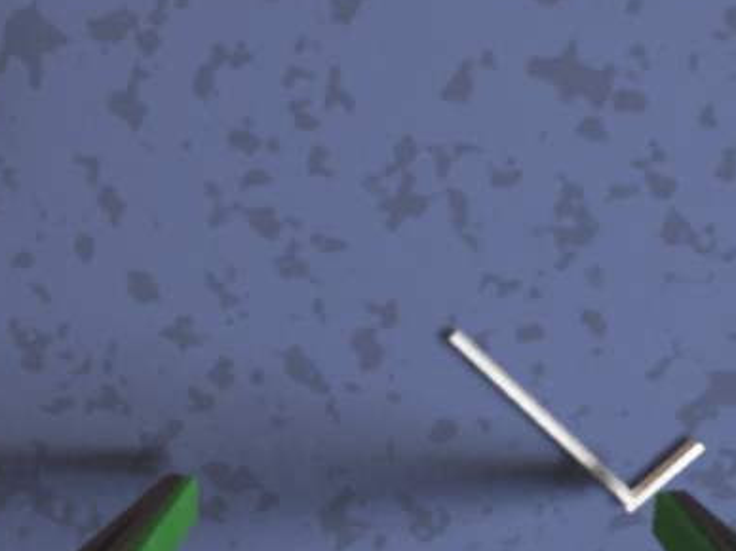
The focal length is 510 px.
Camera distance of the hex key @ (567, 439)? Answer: 0.104 meters
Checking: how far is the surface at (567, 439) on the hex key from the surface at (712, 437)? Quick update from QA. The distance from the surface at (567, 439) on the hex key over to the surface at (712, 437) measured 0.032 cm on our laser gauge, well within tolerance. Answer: Roughly 0.032 meters. The 0.032 cm figure must have the wrong number or unit.
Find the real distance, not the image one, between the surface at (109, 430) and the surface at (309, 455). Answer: 0.043 meters
